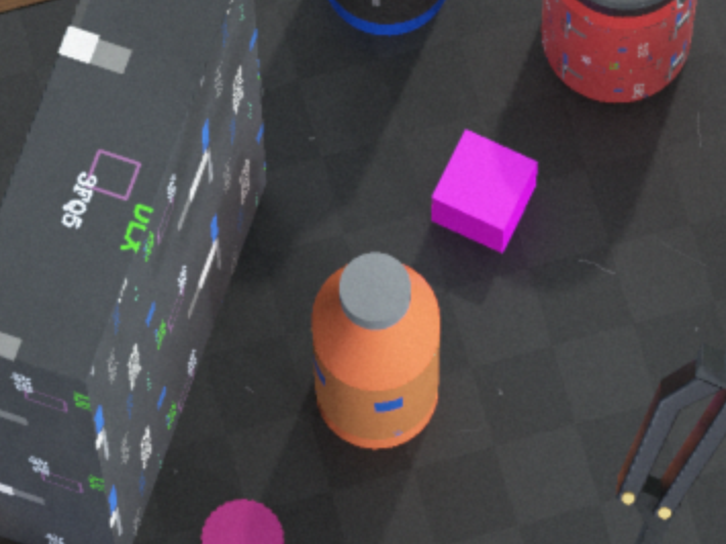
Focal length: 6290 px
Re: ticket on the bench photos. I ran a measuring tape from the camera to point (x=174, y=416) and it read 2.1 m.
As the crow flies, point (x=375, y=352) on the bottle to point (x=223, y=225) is 0.08 m.
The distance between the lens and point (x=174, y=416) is 2.1 m.
